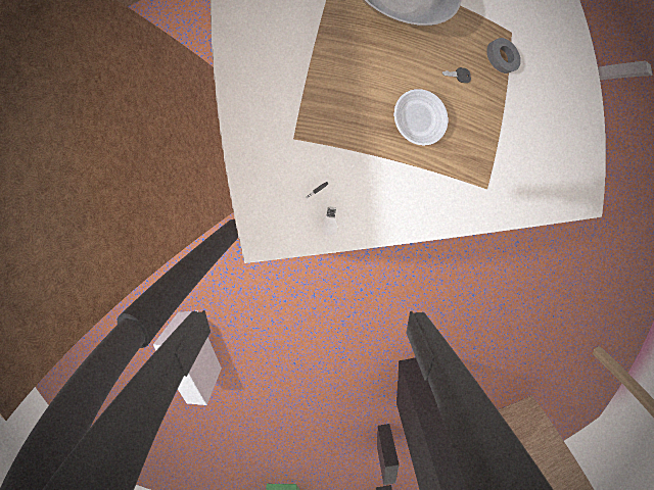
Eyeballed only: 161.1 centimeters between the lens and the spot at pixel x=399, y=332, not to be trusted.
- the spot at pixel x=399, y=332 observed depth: 144.3 centimeters
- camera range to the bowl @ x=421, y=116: 36 centimeters
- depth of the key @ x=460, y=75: 33.6 centimeters
